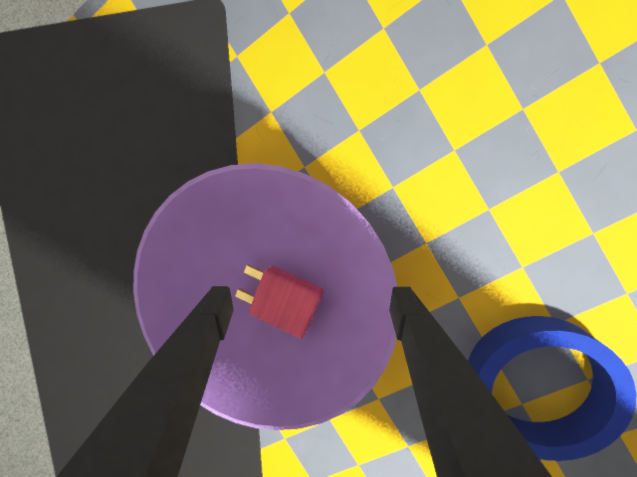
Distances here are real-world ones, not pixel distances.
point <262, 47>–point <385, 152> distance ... 12.1 cm
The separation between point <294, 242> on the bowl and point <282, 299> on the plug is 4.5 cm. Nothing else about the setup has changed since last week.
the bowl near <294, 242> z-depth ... 25.2 cm
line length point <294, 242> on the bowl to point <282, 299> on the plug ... 4.5 cm
